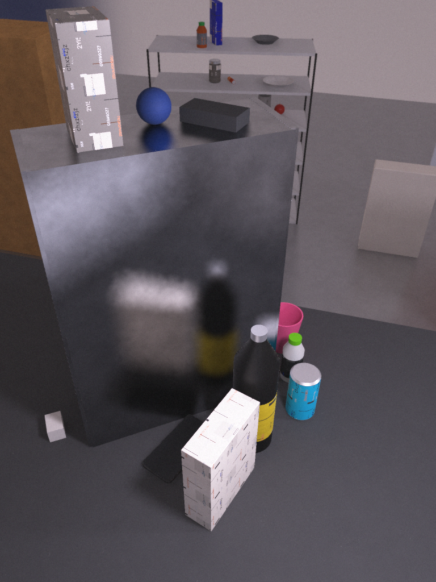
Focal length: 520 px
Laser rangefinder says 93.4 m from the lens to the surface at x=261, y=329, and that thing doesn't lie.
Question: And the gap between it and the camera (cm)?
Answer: I think there's been a mix-up: it looks like 93.4 cm, not 93.4 m.

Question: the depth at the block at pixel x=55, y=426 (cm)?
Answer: about 110.1 cm

